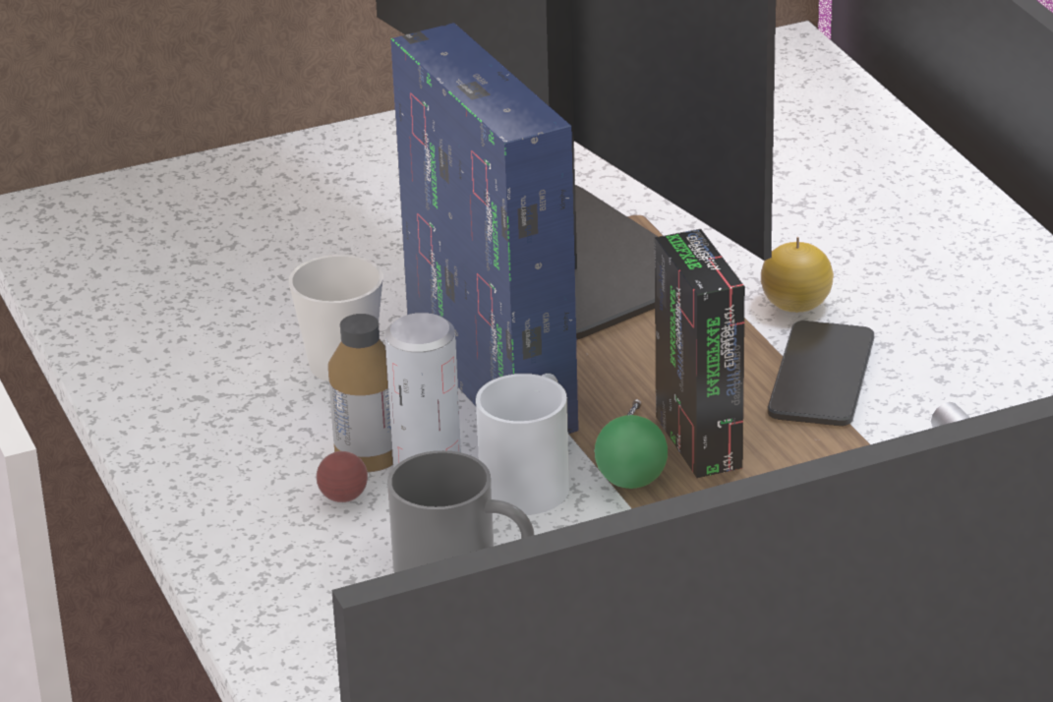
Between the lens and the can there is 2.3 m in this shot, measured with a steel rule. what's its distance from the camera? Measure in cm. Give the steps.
Distance = 230.0 cm (your figure)
No estimate is needed, so the answer is 230.0 cm.
